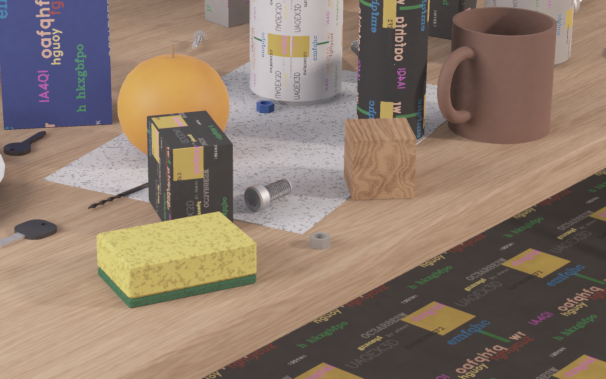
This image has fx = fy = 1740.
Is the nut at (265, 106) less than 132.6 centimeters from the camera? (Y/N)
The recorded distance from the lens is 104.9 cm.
Y
